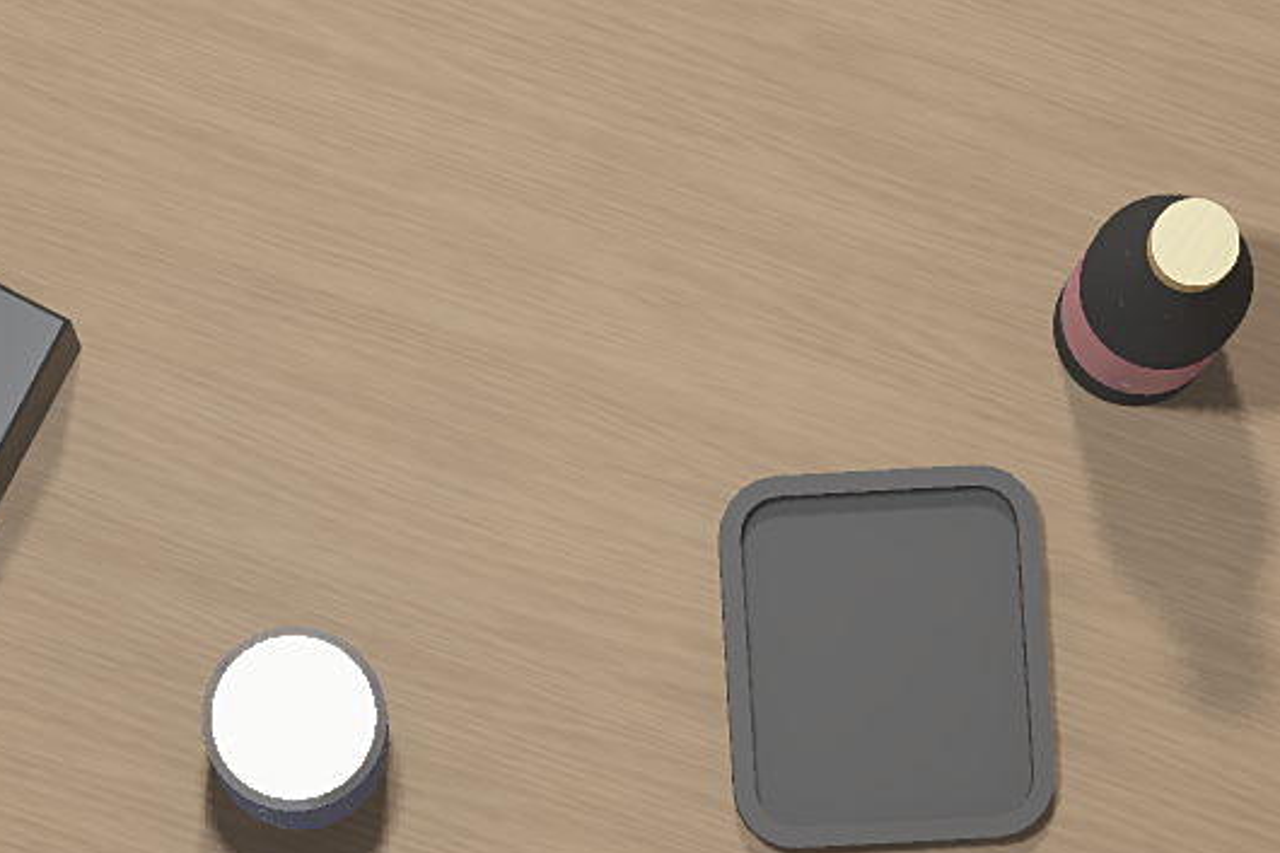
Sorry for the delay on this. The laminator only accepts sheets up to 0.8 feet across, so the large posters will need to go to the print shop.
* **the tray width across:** 0.4 feet.
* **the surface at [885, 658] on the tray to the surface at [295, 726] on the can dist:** 0.8 feet.
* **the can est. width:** 0.2 feet.
